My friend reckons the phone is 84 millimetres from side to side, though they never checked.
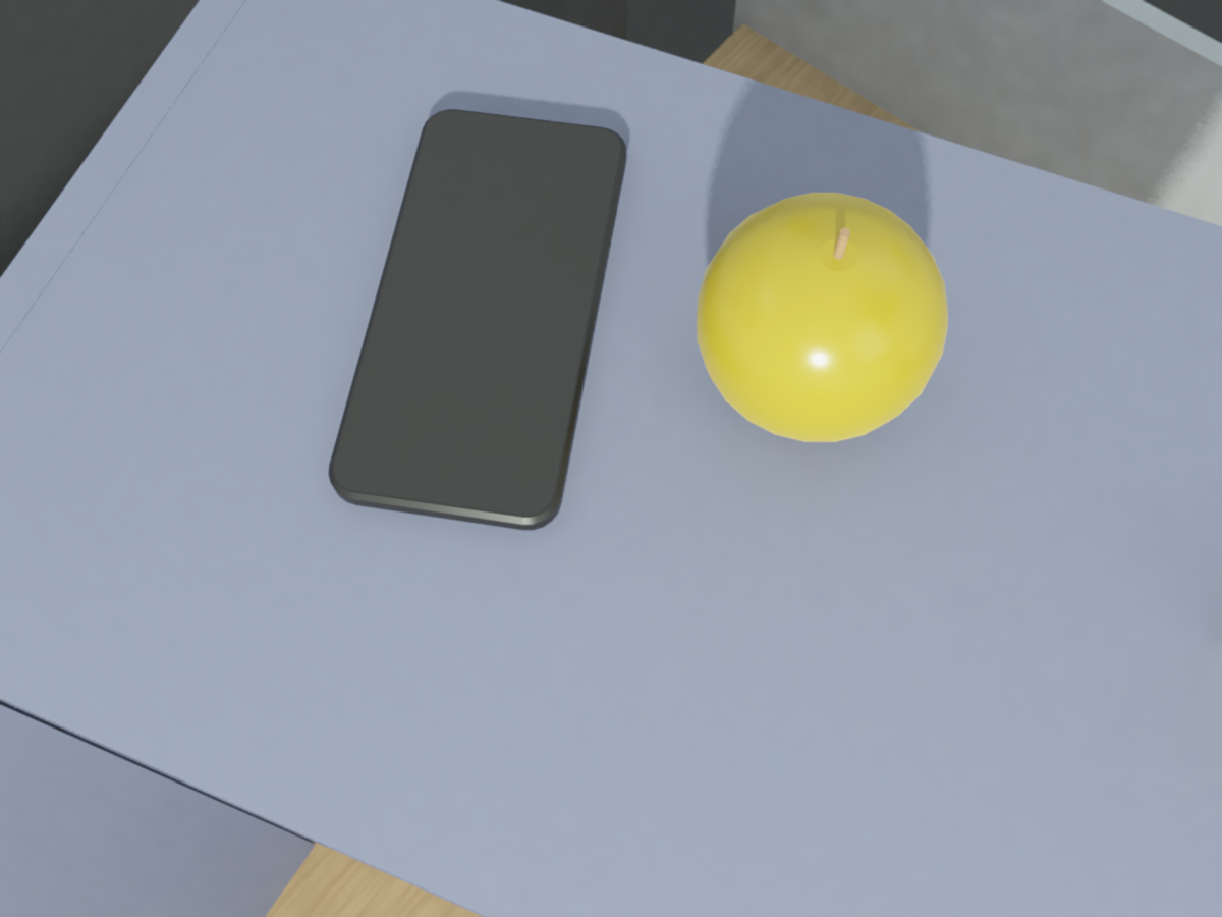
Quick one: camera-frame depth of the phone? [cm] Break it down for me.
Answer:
Physical size ≈ 6.8 cm
Edge pixels: (375, 296), (592, 337)
Apparent size = √((592 − 375)² + (337 − 296)²) = 221 px
Focal length ≈ 1190 px
Depth = focal length × physical size ÷ apparent size = 1190 × 6.8 ÷ 221 = 36.6 cm
